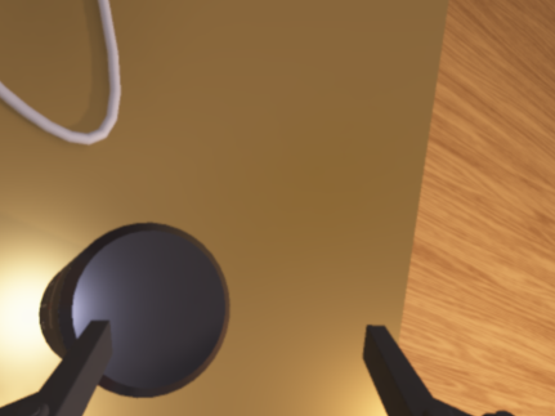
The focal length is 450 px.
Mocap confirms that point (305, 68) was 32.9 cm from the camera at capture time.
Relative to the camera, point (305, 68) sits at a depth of 32.9 cm.
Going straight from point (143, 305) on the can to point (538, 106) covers 208.2 cm.
